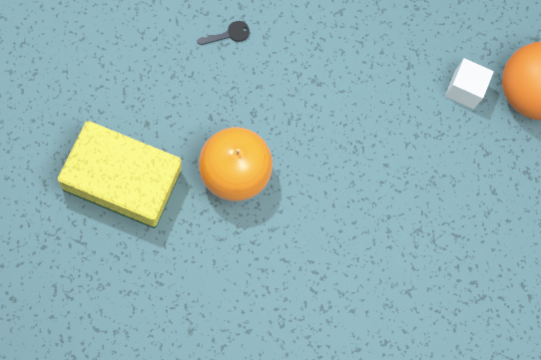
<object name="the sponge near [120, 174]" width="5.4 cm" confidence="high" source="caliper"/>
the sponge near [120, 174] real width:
5.4 cm
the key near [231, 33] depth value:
76.9 cm
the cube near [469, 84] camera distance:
74.3 cm
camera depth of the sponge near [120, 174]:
68.9 cm
